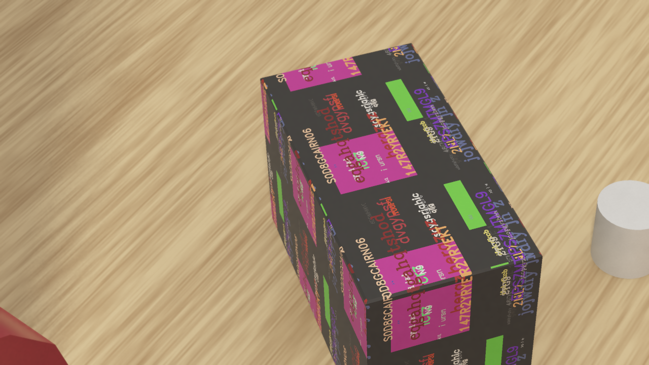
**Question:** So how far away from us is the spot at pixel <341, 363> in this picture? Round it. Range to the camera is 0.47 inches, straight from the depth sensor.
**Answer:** About 20 inches, going by the photo. Is 0.47 inches a typo?

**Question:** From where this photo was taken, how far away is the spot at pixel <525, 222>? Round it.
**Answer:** 23 inches

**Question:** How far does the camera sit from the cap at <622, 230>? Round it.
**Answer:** 21 inches

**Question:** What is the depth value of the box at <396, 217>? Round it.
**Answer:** 19 inches

